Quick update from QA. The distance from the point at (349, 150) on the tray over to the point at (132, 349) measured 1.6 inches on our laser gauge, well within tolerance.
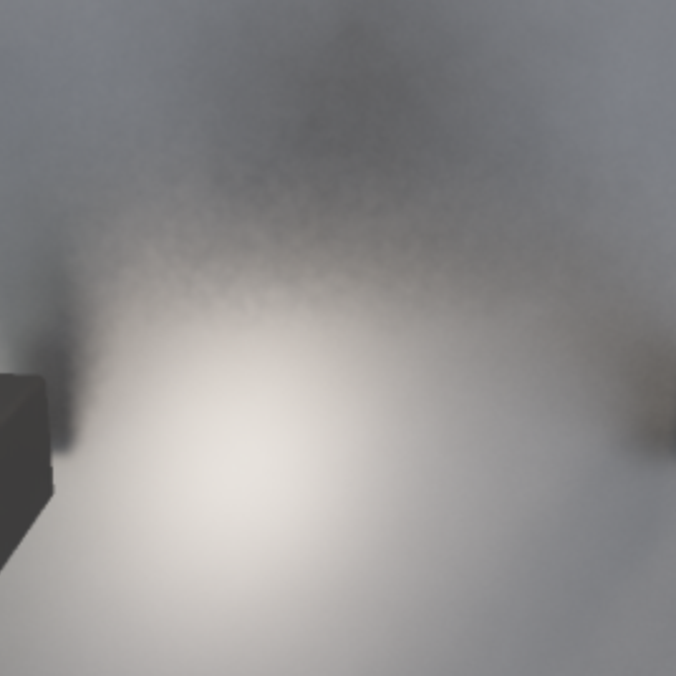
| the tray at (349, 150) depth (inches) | 4 |
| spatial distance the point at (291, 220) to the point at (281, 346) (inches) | 0.7 |
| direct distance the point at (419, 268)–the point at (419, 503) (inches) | 1.4 |
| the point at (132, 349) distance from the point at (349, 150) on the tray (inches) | 1.6 |
